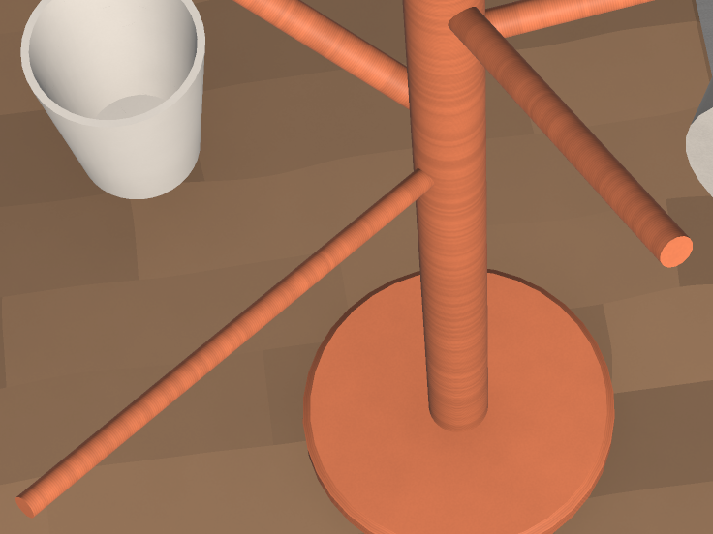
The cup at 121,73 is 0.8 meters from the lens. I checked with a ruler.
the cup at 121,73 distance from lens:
0.8 meters.
